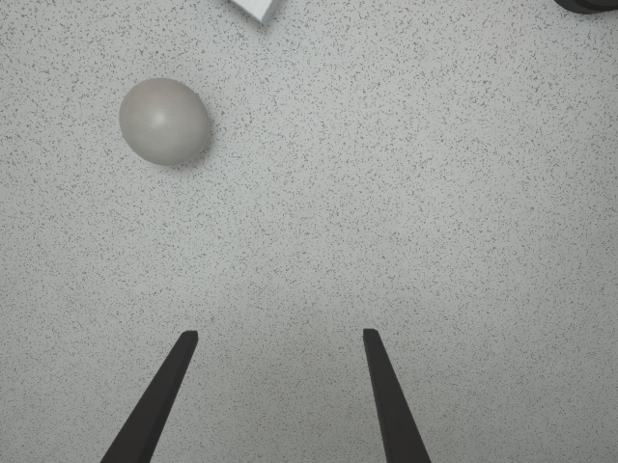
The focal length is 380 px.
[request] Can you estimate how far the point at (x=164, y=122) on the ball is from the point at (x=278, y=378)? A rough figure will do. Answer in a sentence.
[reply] The 3D distance between the point at (x=164, y=122) on the ball and the point at (x=278, y=378) comes to 30 centimeters.
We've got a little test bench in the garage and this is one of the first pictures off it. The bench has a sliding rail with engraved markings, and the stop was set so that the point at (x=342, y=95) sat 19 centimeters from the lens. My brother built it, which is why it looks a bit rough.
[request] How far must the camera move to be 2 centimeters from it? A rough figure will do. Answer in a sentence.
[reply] That comes to 17 centimeters.
